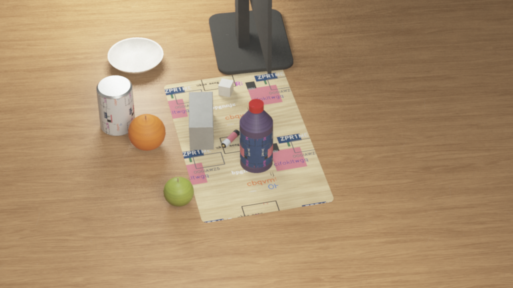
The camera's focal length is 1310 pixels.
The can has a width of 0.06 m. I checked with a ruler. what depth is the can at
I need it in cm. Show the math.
Actual size ≈ 6.0 cm (your figure)
Endpoints: (98, 107), (133, 103)
Size in pixels = √((133 - 98)² + (107 - 103)²) = 35 px
Depth = focal length · actual size / size in pixels = 1310 · 6.0 / 35 = 224.6 cm
